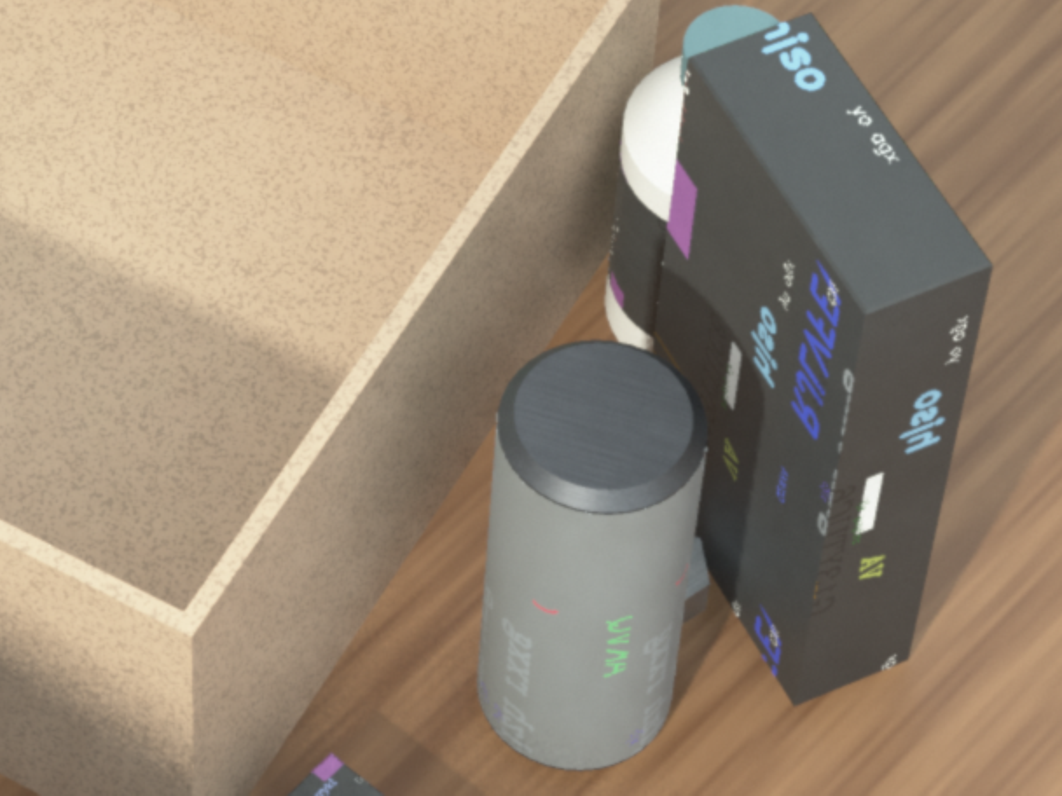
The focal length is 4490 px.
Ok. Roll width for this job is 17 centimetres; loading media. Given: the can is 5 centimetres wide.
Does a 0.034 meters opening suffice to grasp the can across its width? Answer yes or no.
No.
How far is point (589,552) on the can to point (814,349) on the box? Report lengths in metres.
0.074 meters.
